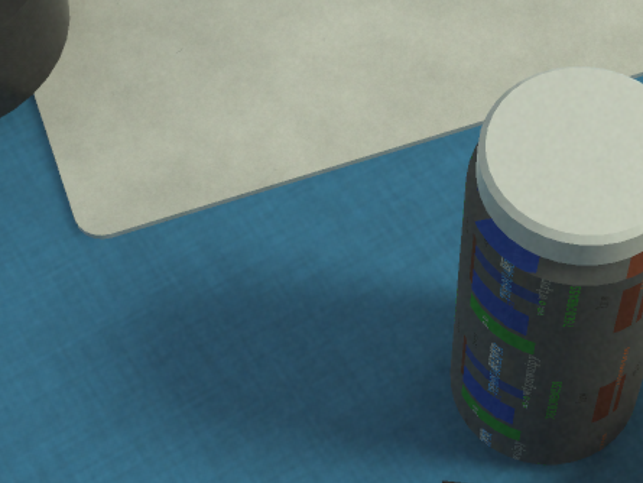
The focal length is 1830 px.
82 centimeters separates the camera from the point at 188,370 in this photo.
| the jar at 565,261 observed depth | 64.1 centimeters |
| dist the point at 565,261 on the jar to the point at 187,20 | 33.4 centimeters |
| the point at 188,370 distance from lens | 82 centimeters |
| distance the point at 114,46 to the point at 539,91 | 30.9 centimeters |
